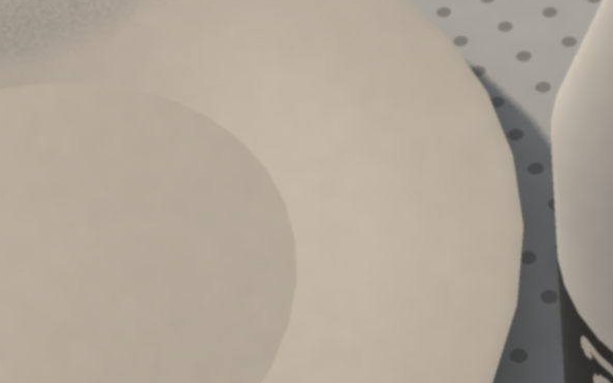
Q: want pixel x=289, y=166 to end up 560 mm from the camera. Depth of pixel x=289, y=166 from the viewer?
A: About 425 mm.
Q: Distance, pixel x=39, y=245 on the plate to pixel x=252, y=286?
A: About 56 mm.
